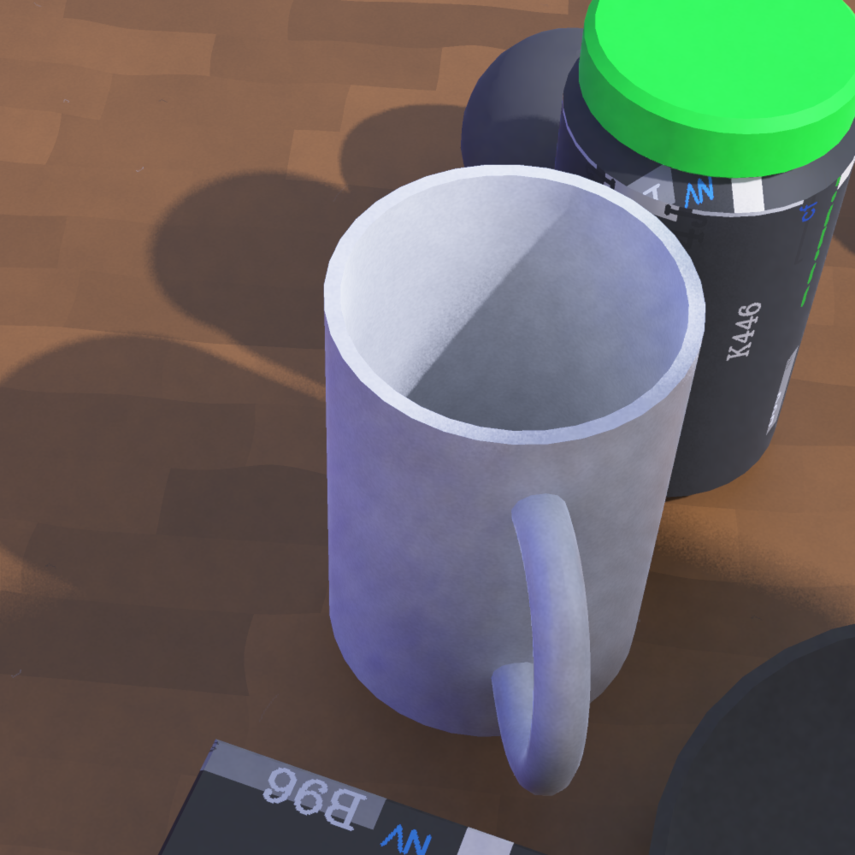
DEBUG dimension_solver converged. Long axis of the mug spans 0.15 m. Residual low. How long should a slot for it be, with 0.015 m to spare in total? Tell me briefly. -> That comes to 0.165 m.
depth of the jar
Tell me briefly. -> That's 0.425 m.
